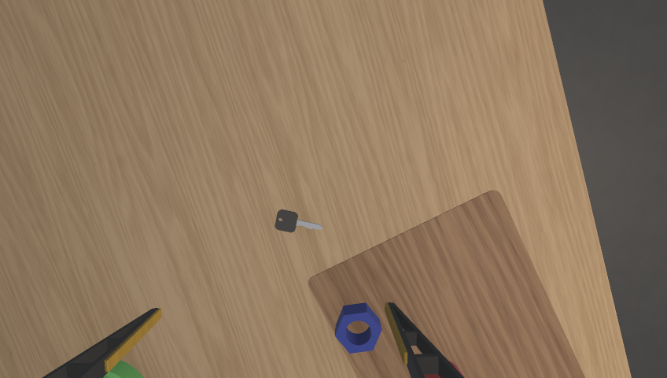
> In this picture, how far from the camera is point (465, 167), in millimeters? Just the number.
332
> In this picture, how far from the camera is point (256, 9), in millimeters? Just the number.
318
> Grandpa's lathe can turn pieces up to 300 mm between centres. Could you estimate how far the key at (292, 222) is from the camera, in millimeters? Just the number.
340
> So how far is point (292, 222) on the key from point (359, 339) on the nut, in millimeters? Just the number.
131
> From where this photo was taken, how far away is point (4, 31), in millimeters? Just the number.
327
